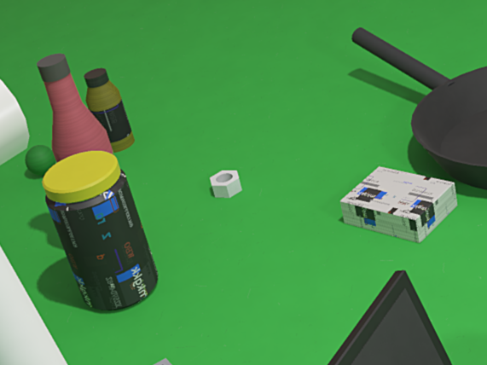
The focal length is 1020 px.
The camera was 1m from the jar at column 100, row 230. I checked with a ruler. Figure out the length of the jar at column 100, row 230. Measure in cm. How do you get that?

Distance ≈ 100.0 cm (given)
Endpoints: (74, 154), (125, 307)
Span in pixels = √((125 - 74)² + (307 - 154)²) = 161 px
True span = distance × span in pixels / focal length = 100.0 × 161 / 1020 = 15.8 cm
